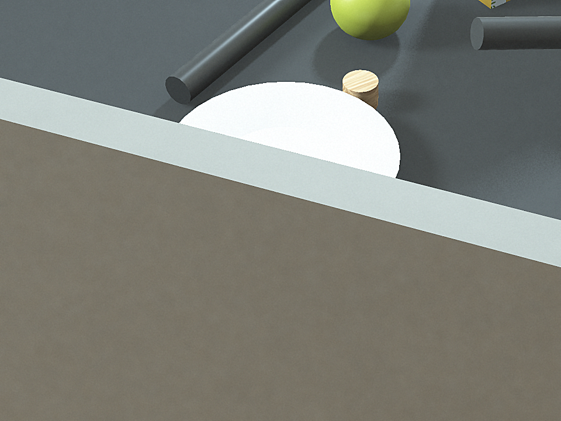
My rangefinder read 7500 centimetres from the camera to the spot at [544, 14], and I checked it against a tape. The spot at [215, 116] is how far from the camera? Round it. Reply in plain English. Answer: Depth: 106 centimetres.
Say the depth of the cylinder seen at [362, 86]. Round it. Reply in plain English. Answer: About 107 centimetres from the camera.
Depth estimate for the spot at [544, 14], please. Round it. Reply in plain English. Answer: That 7500 centimetres doesn't fit this picture. I'd estimate 116 centimetres.
